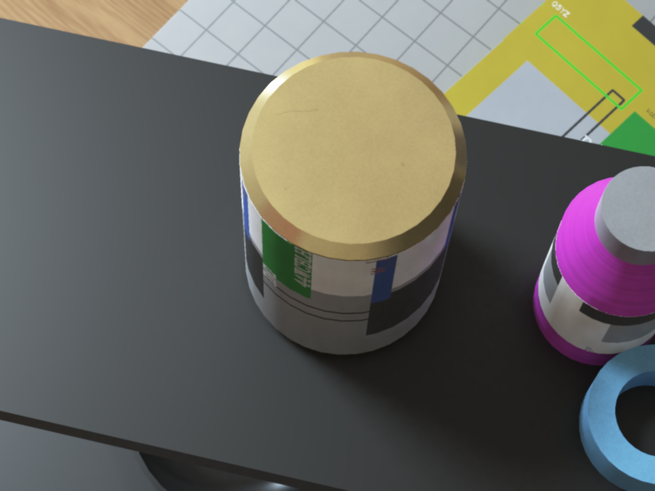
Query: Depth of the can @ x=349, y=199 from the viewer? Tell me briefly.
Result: About 55.4 centimeters.
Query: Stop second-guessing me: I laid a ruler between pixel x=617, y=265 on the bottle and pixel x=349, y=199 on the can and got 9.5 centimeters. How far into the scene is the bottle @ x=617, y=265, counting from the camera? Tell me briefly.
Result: 57.9 centimeters from the camera.
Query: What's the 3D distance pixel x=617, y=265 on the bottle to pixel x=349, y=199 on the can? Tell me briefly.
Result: Straight line: 9.5 centimeters.
